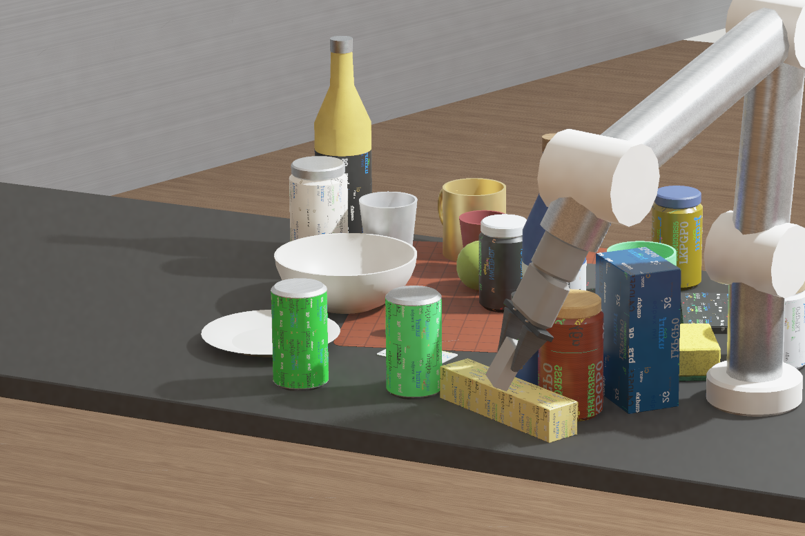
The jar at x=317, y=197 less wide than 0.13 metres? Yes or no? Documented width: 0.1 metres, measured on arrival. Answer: yes
